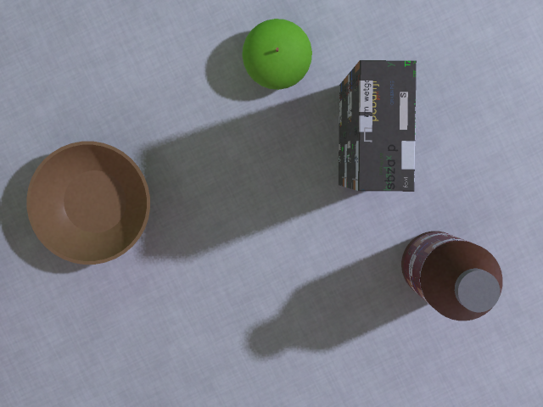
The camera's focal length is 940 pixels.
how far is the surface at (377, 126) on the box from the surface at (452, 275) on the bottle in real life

approx. 13 cm

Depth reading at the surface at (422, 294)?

approx. 74.6 cm

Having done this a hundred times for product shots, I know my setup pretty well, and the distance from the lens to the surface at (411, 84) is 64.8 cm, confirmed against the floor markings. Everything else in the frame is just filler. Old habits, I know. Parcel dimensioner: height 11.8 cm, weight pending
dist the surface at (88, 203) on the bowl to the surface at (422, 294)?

approx. 31 cm

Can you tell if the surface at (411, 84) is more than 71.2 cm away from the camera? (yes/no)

no

